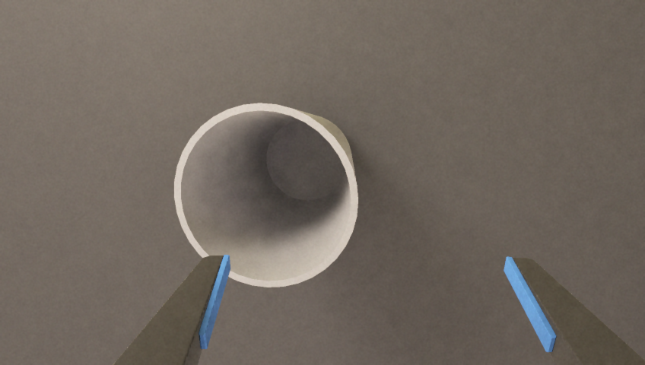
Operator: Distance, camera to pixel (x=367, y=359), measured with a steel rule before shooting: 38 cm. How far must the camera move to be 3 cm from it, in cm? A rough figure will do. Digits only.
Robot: 35
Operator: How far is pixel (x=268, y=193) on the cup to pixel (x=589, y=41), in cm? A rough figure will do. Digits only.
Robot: 22
